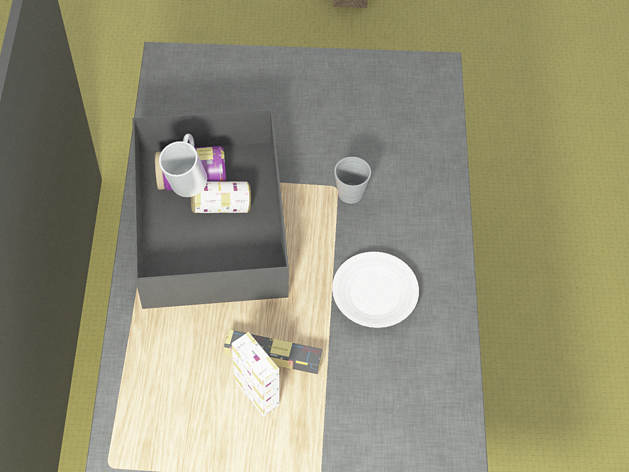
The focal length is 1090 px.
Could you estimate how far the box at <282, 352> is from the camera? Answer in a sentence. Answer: The distance between the lens and the box at <282, 352> is 7 feet.
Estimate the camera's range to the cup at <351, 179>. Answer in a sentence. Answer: In camera coordinates, the cup at <351, 179> has a depth of 7.8 feet.
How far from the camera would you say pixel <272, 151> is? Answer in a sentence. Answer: The distance between the lens and pixel <272, 151> is 7.9 feet.
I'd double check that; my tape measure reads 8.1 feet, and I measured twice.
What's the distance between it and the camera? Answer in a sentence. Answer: The camera is separated from pixel <272, 151> by 8.1 feet.
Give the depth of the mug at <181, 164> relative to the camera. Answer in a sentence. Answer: In camera coordinates, the mug at <181, 164> has a depth of 7.7 feet.
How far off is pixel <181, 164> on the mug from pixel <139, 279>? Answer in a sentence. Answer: Measured point to point, pixel <181, 164> on the mug and pixel <139, 279> are 1 foot apart.
